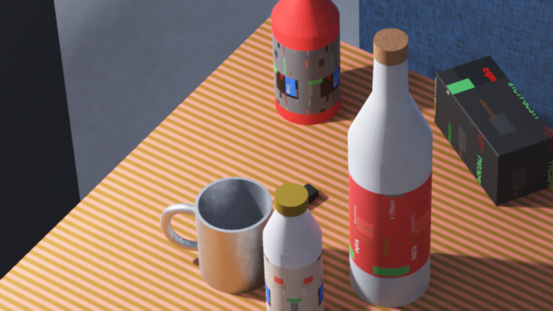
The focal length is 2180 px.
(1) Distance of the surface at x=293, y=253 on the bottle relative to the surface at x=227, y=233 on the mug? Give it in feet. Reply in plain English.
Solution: The straight-line distance between the surface at x=227, y=233 on the mug and the surface at x=293, y=253 on the bottle is 0.3 feet.
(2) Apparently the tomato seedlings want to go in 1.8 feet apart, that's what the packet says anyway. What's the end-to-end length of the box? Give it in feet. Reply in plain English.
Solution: The span of the box along its longest direction is 0.5 feet.
